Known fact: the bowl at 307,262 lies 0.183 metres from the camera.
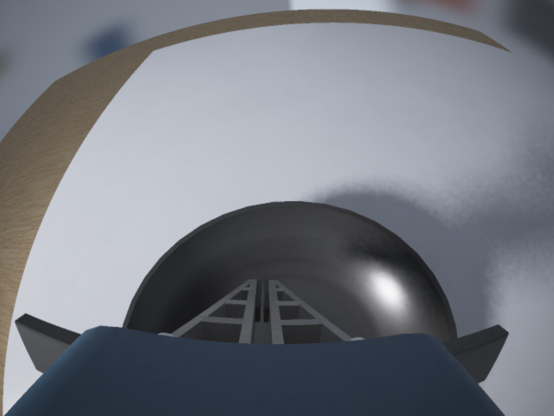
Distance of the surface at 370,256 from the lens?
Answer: 0.165 metres
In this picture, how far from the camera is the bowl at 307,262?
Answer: 0.183 metres
